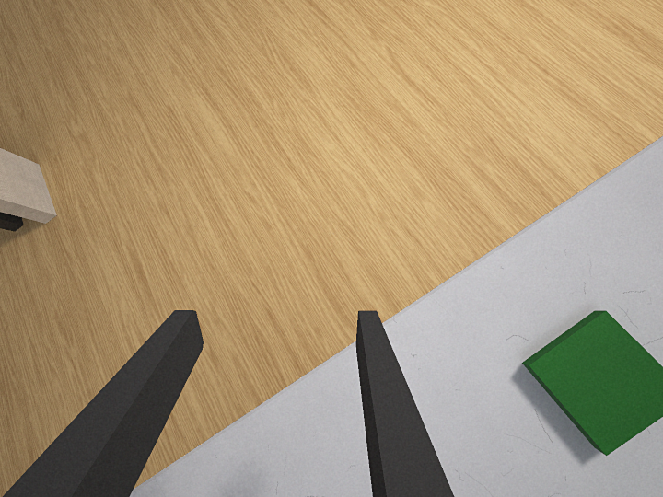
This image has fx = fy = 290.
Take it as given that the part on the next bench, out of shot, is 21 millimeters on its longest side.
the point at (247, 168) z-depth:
1098 millimeters
